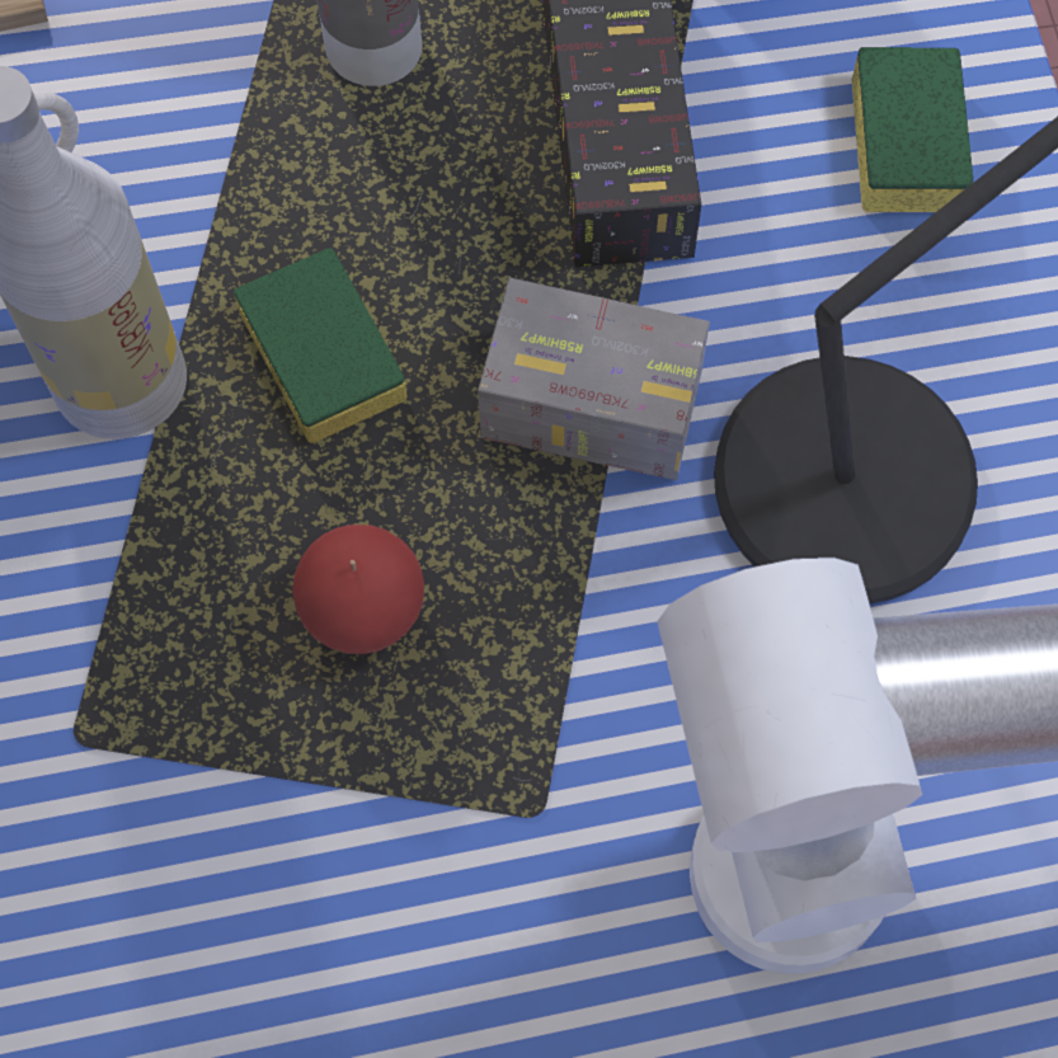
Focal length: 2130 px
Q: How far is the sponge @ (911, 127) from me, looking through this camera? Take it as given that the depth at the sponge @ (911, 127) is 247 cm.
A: 247 cm
